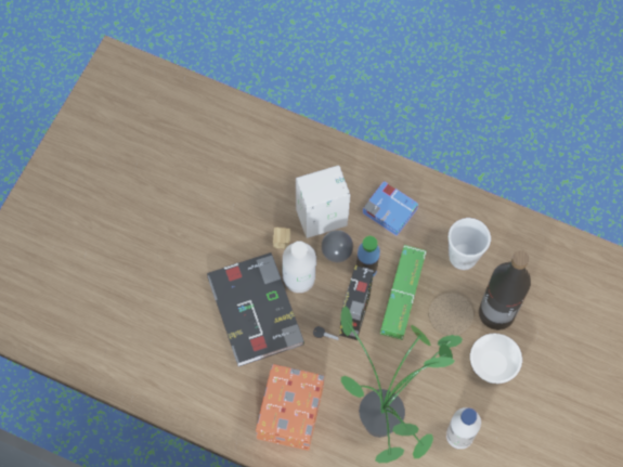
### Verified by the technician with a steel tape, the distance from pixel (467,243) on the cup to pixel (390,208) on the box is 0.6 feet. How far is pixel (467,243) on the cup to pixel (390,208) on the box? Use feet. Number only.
0.6

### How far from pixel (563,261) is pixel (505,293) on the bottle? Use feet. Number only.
1

